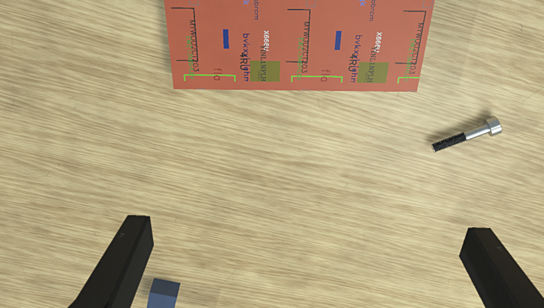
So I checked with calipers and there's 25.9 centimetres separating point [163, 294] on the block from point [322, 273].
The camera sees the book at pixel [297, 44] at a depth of 48.9 centimetres.
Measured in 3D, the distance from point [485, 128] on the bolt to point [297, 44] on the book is 27 centimetres.
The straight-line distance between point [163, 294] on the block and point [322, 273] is 25.9 centimetres.
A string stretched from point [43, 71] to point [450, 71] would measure 50.5 centimetres.
